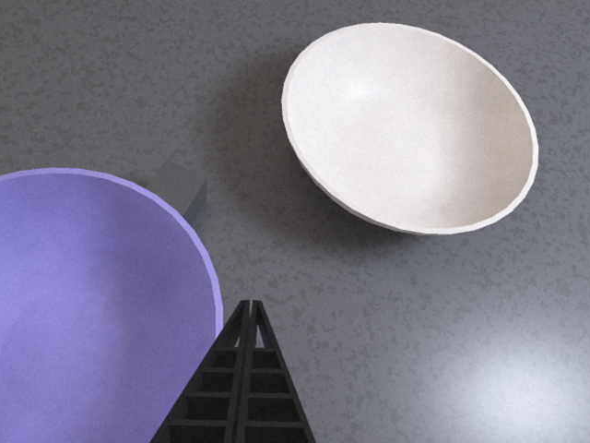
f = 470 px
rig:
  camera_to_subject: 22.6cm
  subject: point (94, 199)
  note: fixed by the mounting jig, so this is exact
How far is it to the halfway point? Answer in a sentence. That comes to 11.3cm.
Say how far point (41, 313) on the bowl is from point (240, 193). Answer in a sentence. It comes to 12.5cm.
